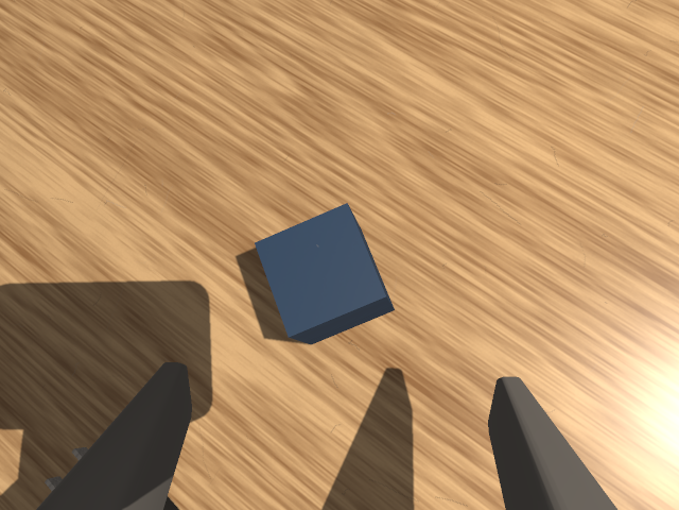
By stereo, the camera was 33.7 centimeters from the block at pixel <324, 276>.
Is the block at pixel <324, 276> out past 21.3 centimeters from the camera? Yes
